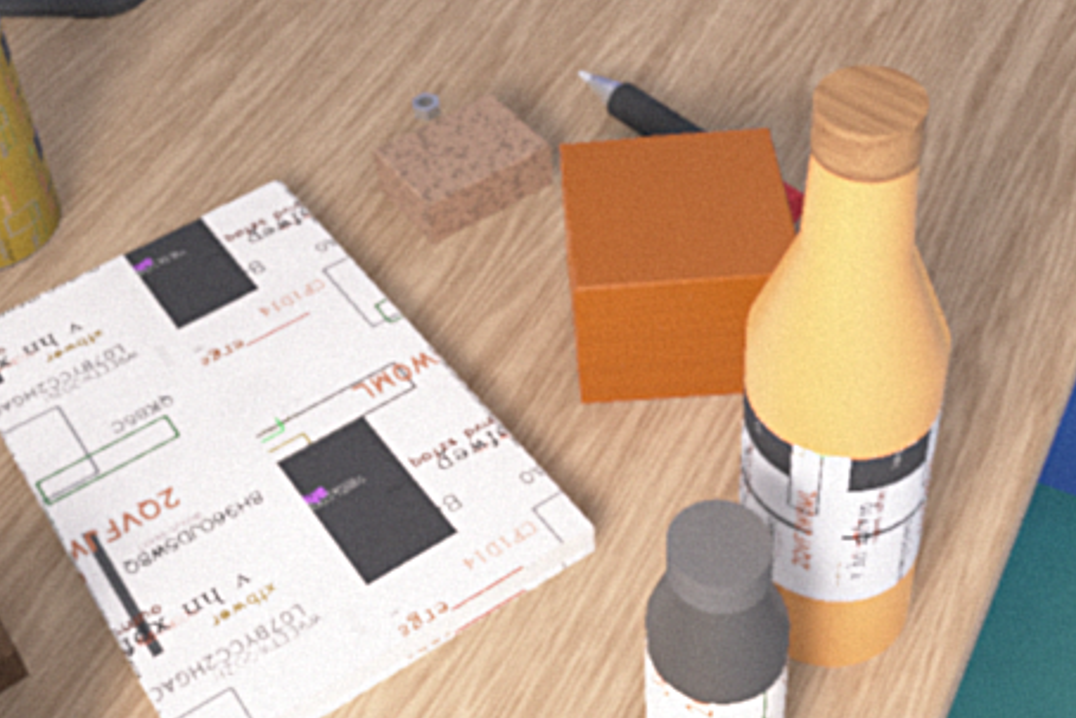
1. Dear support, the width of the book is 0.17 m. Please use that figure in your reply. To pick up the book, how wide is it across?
0.17 m
